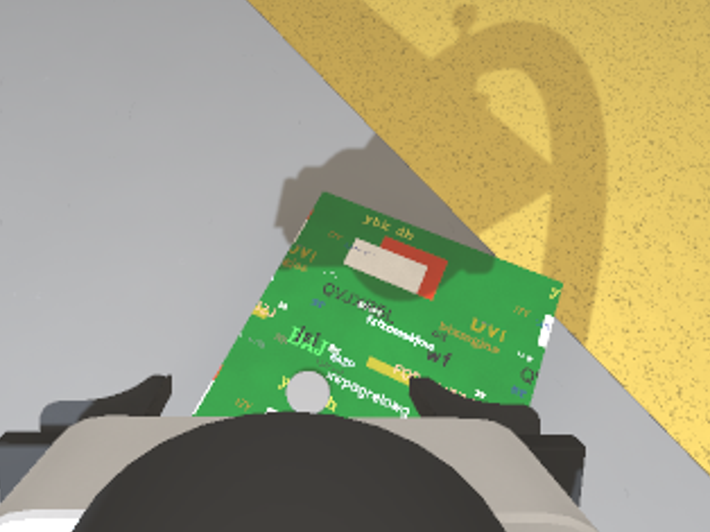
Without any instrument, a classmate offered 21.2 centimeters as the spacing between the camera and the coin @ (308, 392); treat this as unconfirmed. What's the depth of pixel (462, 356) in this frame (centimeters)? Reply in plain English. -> Pixel (462, 356) is at a depth of 24.6 centimeters.
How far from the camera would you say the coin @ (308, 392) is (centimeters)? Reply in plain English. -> Along the camera's viewing axis, the coin @ (308, 392) is 22.8 centimeters out.
